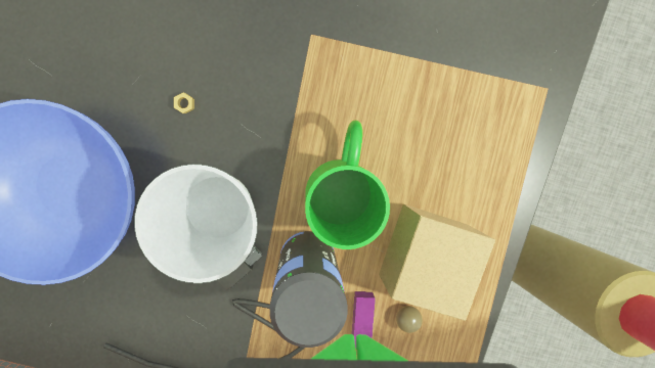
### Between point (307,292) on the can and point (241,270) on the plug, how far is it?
13.8 centimetres

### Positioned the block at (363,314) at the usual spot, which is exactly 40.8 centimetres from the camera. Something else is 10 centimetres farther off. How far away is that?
50.8 centimetres

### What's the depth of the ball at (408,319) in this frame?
40.3 centimetres

